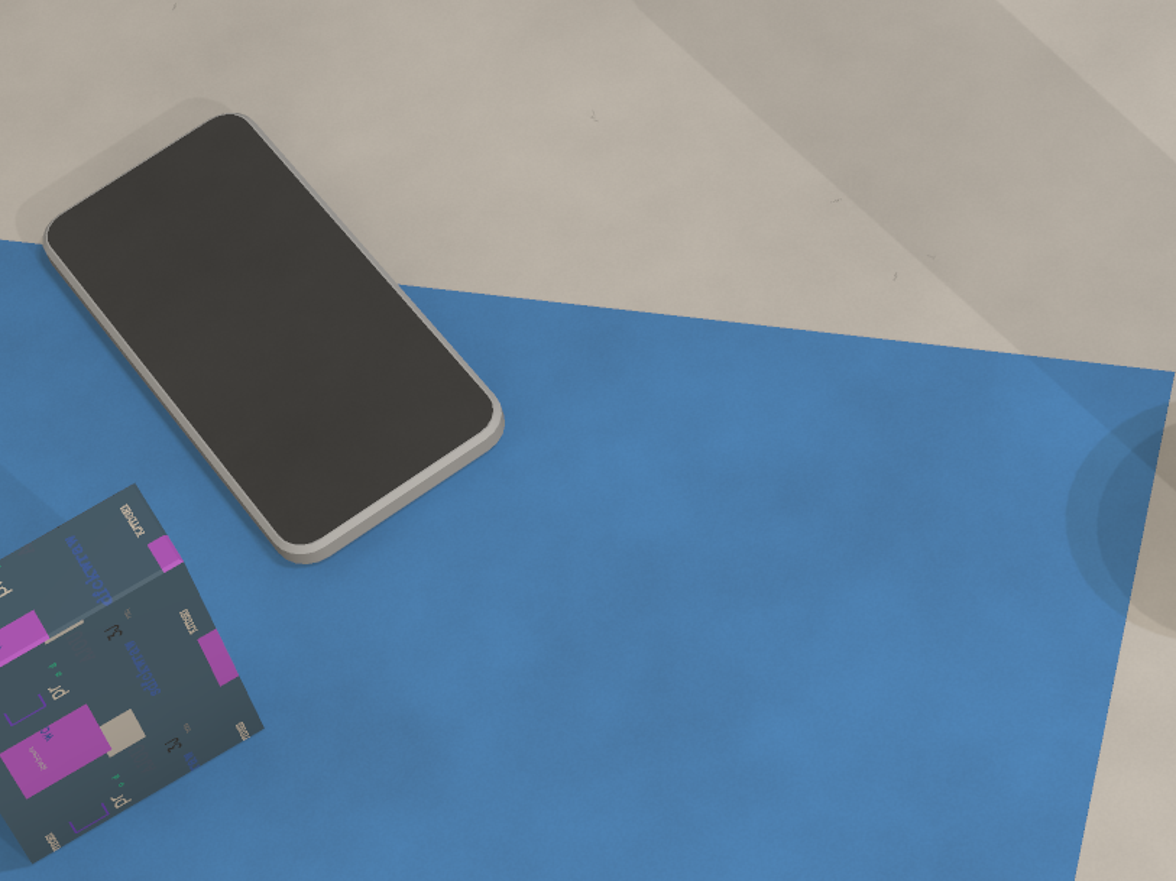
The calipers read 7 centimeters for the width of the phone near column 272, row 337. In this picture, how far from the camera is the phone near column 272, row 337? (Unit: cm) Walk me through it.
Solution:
Real span = 7.0 cm (as stated)
Opposite edges: (169, 414), (370, 255)
Span in pixels = sqrt((370 - 169)^2 + (414 - 255)^2) = 256 px
Focal length: about 3500 px
Distance from the camera = focal length * real span / span in pixels = 3500 * 7.0 / 256 = 95.7 cm
